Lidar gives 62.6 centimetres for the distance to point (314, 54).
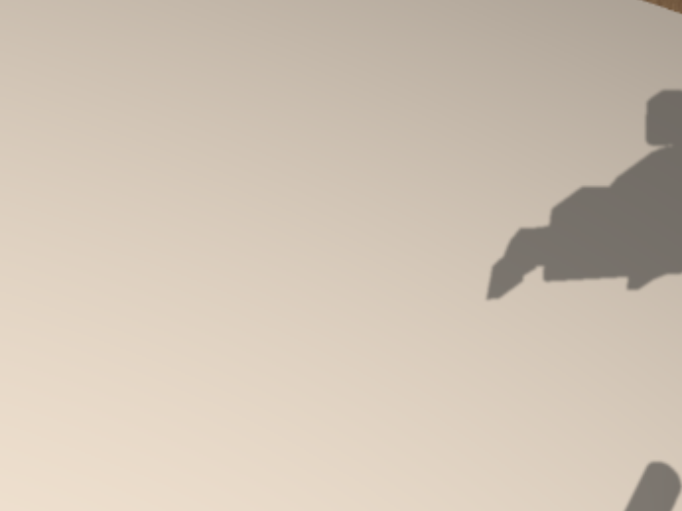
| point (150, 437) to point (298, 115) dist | 31.8 centimetres. |
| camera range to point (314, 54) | 62.6 centimetres. |
